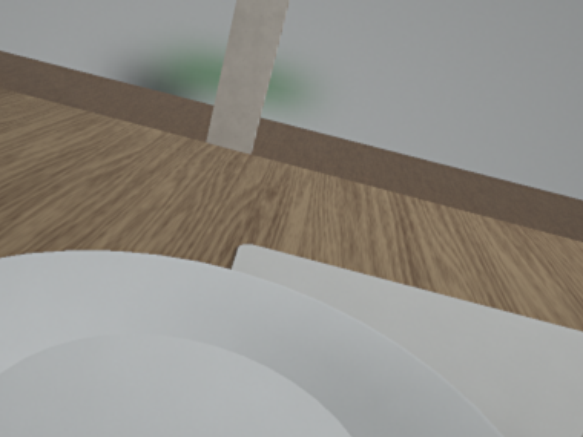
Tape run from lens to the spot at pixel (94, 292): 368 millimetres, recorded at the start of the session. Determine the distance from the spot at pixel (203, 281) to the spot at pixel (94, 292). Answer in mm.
Roughly 79 millimetres
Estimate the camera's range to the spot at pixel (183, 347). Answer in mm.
Roughly 357 millimetres
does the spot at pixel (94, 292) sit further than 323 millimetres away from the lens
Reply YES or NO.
YES
